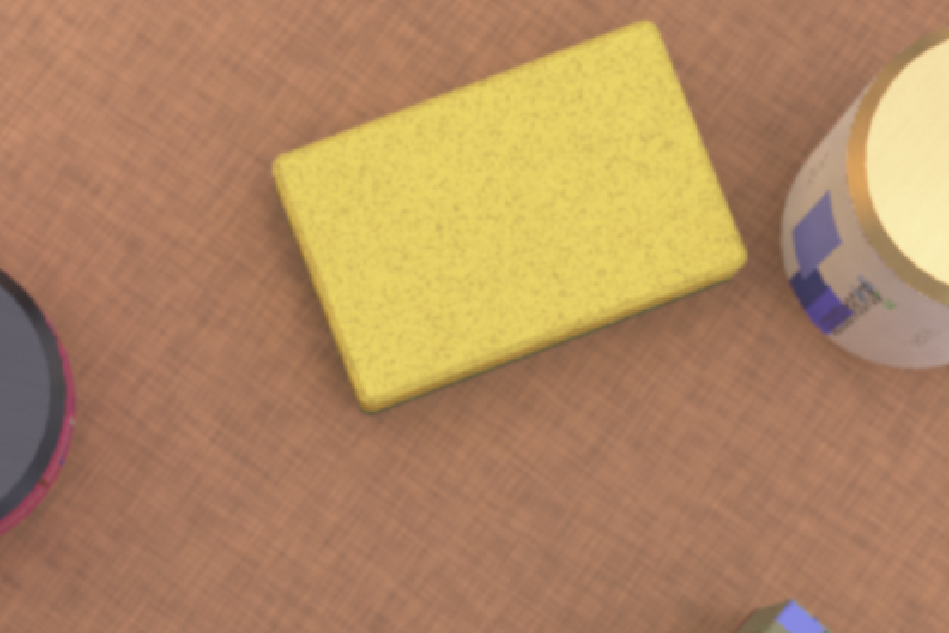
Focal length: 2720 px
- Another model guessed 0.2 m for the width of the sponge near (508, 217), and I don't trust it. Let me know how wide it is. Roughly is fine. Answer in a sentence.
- The true width of the sponge near (508, 217) is 0.08 m.
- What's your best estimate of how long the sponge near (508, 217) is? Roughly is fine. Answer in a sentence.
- The span of the sponge near (508, 217) along its longest direction is 0.11 m.
